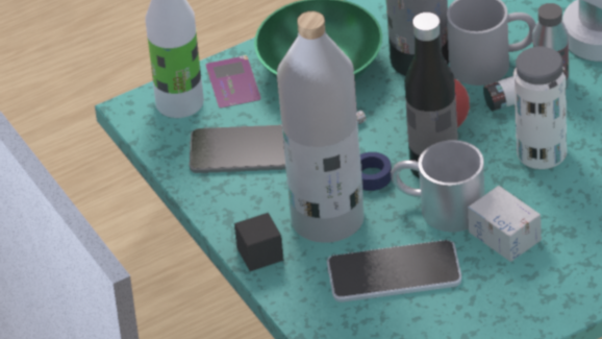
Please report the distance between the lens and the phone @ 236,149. 14.2 ft
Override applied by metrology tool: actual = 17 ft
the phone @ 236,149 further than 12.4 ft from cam Yes
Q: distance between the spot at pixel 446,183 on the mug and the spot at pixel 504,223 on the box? 0.3 ft
